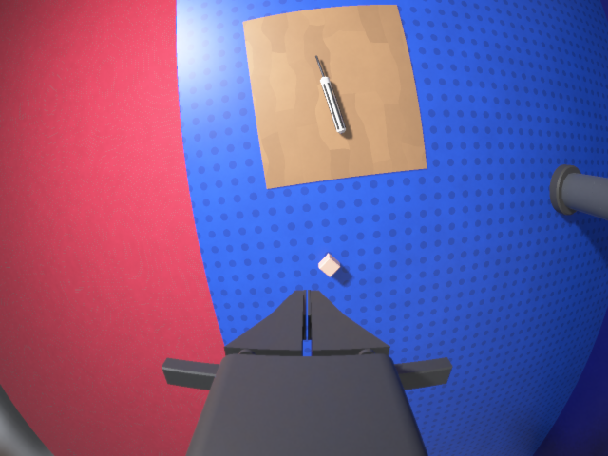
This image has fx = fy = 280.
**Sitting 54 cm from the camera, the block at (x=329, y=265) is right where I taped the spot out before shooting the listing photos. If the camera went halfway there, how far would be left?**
27 cm

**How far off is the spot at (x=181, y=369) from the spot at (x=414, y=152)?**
52.5 cm

